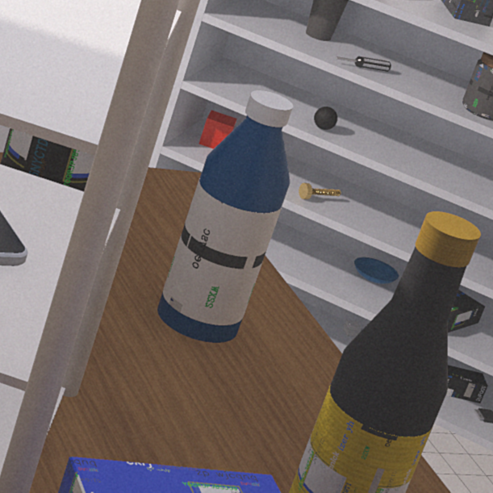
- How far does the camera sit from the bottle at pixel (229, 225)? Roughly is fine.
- About 1.2 metres
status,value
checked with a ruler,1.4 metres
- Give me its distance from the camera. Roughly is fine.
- 1.4 metres
